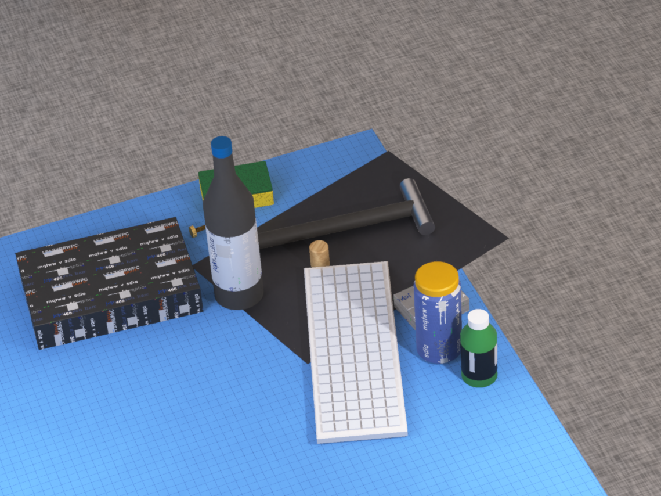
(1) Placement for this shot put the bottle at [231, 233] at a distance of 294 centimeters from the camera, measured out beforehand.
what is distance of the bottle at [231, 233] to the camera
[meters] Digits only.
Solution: 2.94
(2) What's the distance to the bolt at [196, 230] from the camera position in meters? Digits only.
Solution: 3.14
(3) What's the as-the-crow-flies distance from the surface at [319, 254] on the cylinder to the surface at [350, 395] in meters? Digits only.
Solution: 0.25
